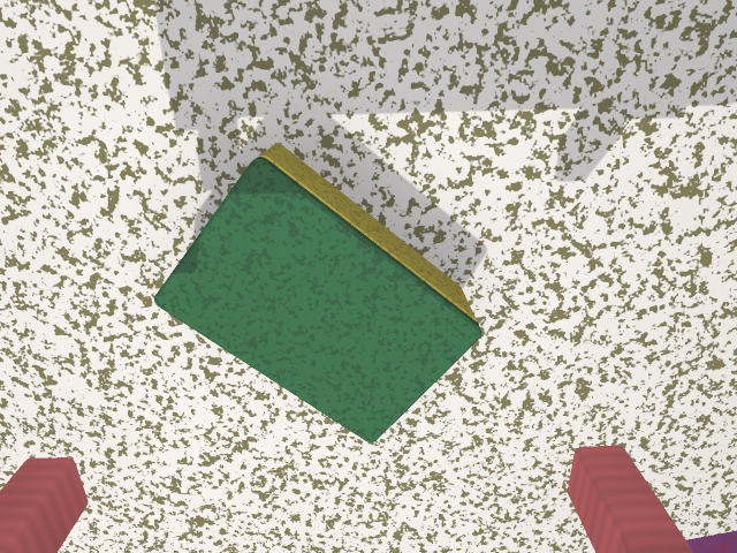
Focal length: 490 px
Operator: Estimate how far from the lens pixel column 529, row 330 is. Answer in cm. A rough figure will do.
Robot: 20 cm
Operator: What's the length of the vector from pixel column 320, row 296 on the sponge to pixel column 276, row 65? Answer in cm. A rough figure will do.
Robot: 8 cm
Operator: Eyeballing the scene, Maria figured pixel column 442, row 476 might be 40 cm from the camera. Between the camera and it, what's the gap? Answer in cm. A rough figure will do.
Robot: 23 cm
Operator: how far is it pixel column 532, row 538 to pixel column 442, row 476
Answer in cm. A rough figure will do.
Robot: 6 cm
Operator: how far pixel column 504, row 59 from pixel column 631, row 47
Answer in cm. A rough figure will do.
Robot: 4 cm
